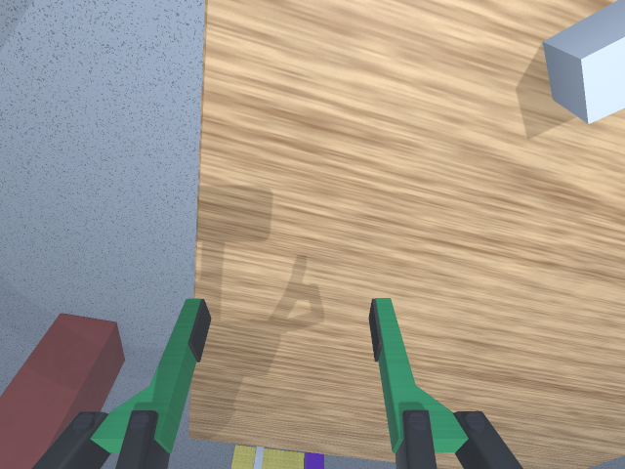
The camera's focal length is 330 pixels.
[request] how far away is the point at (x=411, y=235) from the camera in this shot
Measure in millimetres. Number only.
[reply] 280
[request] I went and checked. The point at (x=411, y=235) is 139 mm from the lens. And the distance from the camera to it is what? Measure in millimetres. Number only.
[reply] 139
